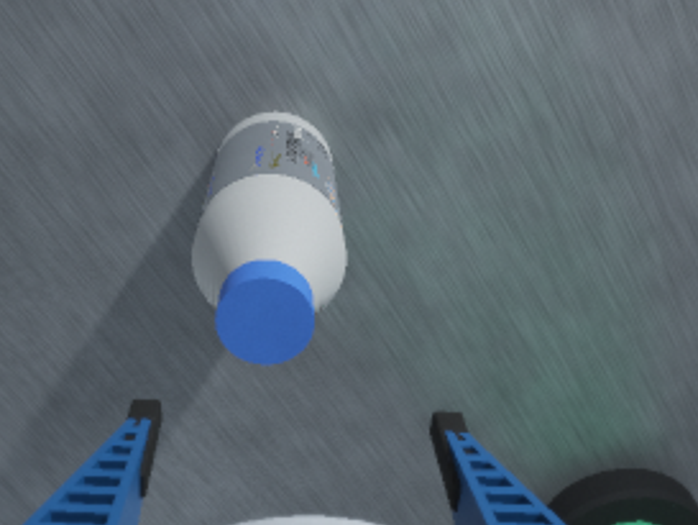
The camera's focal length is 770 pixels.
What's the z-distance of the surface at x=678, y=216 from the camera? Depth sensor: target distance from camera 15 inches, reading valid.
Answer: I'll go with the given 15 inches.
